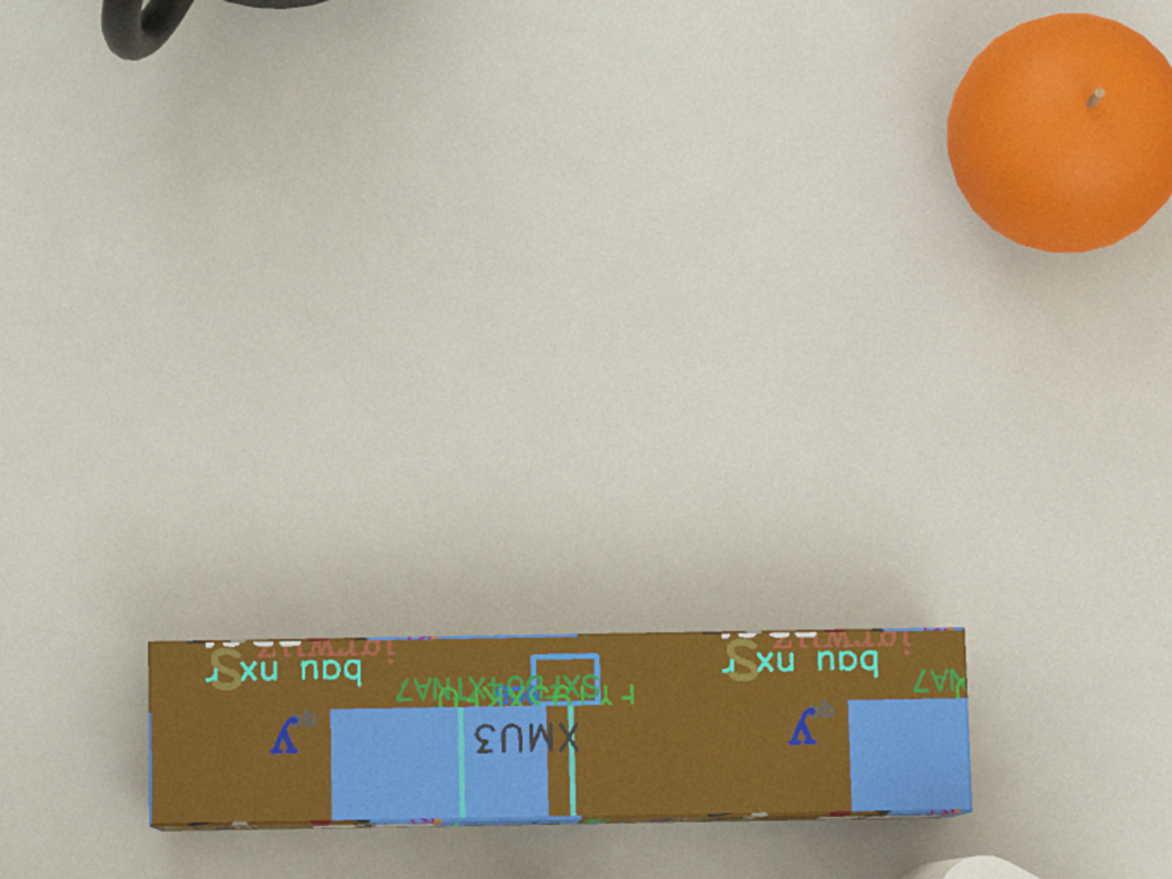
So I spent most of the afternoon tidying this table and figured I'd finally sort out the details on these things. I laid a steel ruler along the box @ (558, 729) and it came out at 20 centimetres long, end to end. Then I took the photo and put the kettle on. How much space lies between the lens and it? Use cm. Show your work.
True size = 20.0 cm (given)
Edges: (148, 736), (967, 722)
Apparent size = √((967 - 148)² + (736 - 722)²) = 819 px
Focal length ≈ 3020 px
Depth = focal length × true size / apparent size = 3020 × 20.0 / 819 = 73.7 cm
